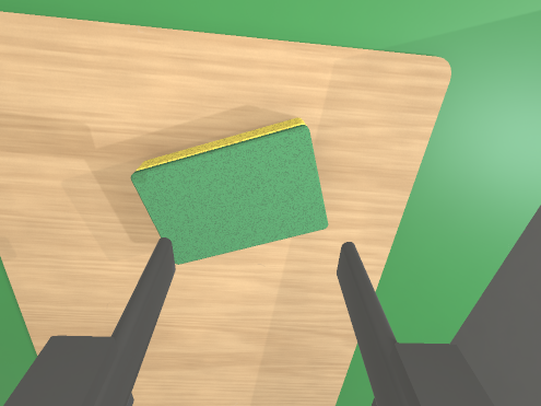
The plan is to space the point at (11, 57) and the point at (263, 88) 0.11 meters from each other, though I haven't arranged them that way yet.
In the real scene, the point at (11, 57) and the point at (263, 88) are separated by 0.14 meters, point to point.
